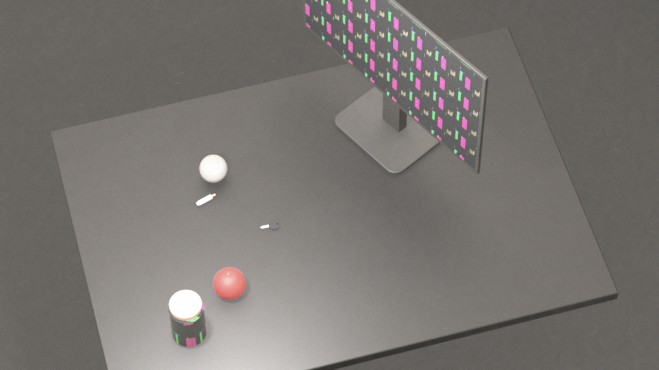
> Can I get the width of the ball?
0.06m
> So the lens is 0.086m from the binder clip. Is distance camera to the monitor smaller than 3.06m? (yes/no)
No
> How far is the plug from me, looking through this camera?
4.45m
